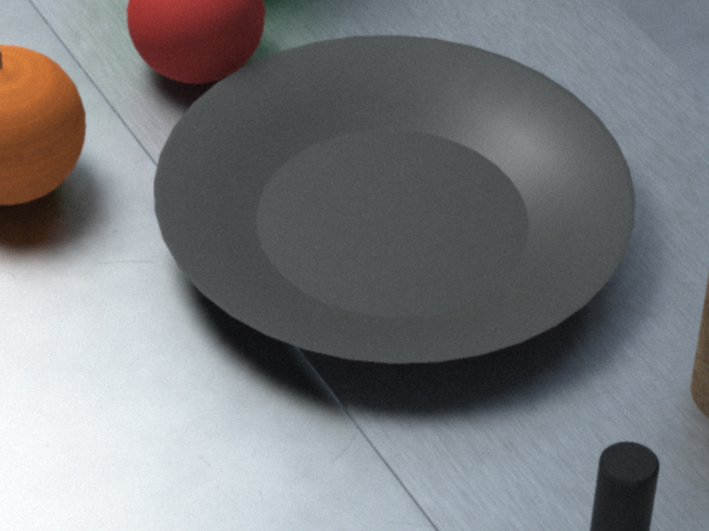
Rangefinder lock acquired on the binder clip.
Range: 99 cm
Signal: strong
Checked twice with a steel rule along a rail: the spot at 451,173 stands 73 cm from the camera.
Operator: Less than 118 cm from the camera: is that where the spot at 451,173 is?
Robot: yep
